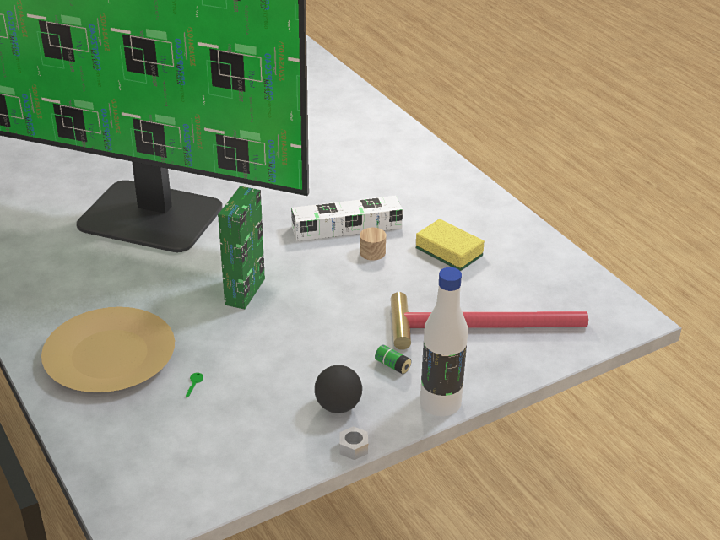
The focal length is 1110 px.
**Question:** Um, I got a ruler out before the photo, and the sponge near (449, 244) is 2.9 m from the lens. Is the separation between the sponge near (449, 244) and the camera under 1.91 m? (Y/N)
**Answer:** N

